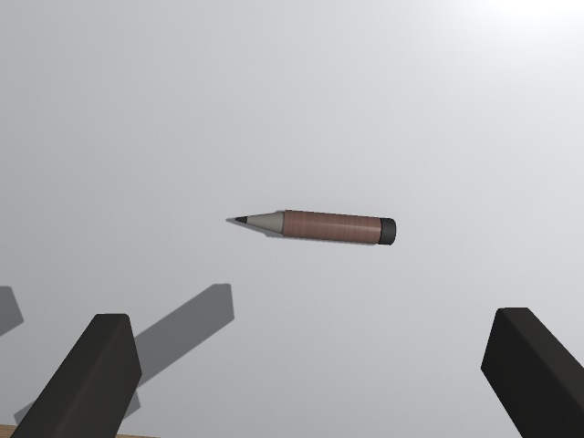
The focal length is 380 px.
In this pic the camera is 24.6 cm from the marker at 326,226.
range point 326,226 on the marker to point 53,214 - 18.9 cm
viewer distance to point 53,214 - 26.3 cm
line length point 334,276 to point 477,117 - 14.3 cm
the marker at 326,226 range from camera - 24.6 cm
